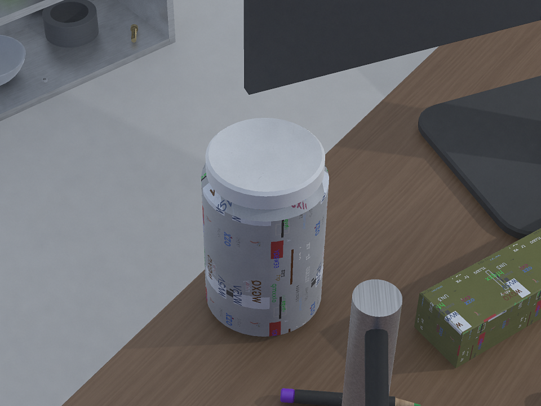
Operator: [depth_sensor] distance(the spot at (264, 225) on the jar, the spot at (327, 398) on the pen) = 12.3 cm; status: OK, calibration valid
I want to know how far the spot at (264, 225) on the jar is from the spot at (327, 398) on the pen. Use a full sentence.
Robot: The straight-line distance between the spot at (264, 225) on the jar and the spot at (327, 398) on the pen is 12.3 cm.
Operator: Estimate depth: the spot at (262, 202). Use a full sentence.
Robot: The distance from the camera to the spot at (262, 202) is 65.7 cm.
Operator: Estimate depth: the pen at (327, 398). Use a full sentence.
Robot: Relative to the camera, the pen at (327, 398) sits at a depth of 69.8 cm.
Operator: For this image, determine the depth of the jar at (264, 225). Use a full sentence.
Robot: The distance from the camera to the jar at (264, 225) is 66.6 cm.
